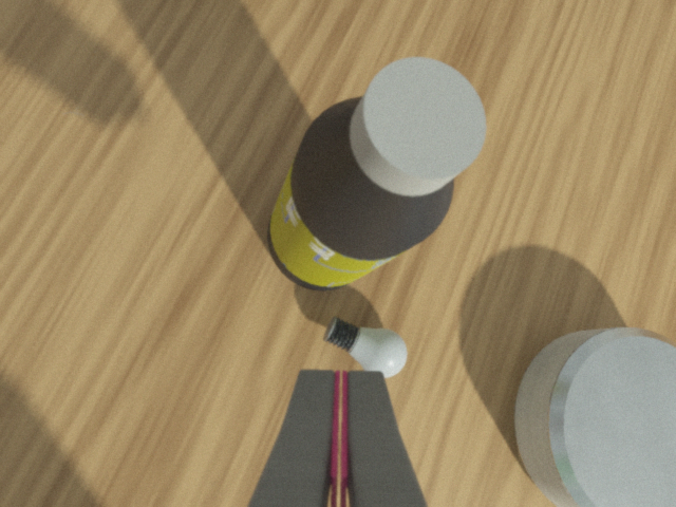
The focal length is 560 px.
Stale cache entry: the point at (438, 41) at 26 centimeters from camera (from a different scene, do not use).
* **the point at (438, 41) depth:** 28 centimeters.
